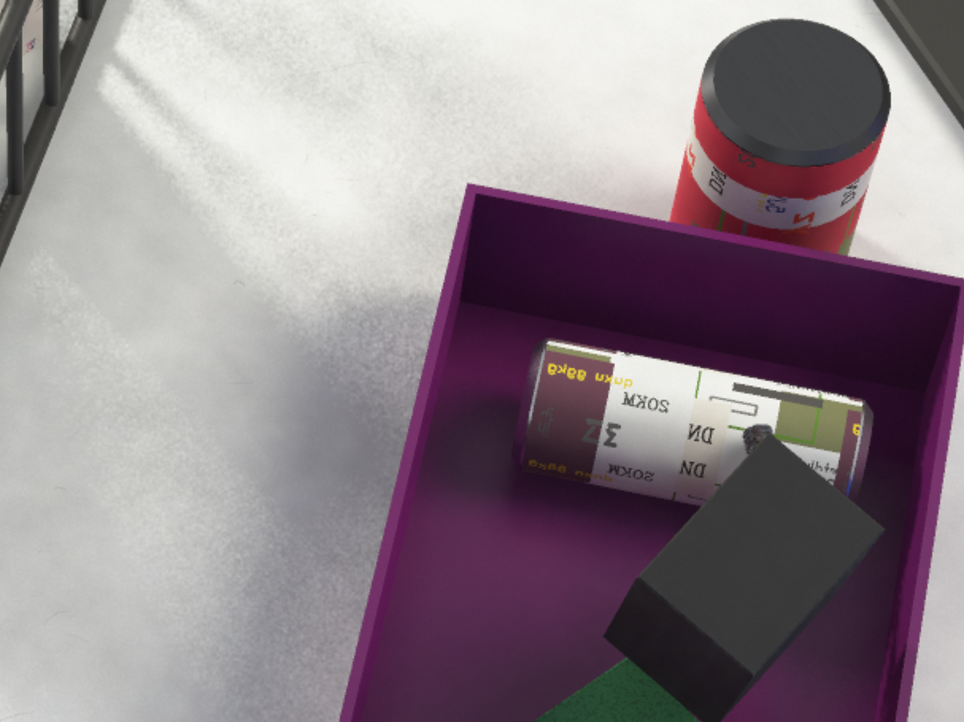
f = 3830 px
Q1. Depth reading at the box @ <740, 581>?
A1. 1.35 m.

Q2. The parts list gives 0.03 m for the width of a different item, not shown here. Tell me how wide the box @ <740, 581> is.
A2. 0.05 m.

